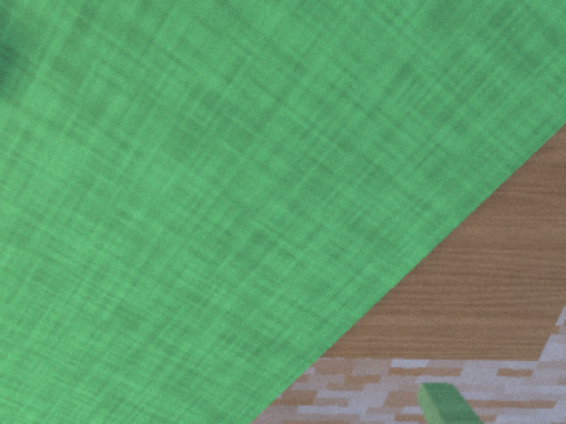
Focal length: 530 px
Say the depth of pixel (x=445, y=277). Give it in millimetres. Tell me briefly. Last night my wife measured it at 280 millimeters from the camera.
280 millimeters, going by the figure you gave.
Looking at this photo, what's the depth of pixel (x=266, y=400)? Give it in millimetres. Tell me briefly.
The camera is 300 millimeters from pixel (x=266, y=400).
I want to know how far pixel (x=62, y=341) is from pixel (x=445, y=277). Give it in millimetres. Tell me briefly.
Straight line: 203 millimeters.
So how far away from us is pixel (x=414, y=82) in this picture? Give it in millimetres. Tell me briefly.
It's 232 millimeters away.
